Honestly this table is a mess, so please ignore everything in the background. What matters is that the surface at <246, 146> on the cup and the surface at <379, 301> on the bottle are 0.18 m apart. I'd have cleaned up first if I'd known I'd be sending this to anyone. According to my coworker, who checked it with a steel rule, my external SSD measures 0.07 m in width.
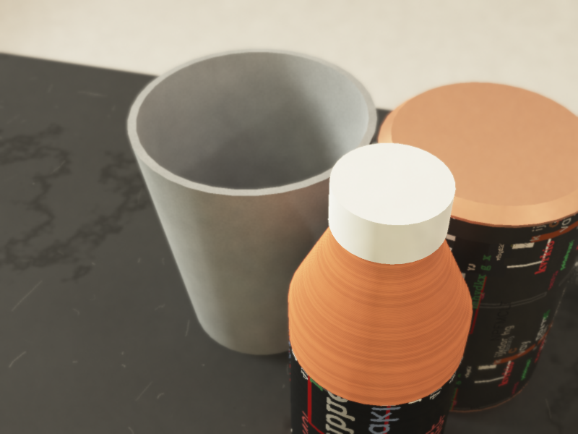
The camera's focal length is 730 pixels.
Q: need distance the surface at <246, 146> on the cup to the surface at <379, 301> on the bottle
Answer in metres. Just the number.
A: 0.18
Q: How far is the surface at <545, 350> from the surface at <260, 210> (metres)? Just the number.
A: 0.18
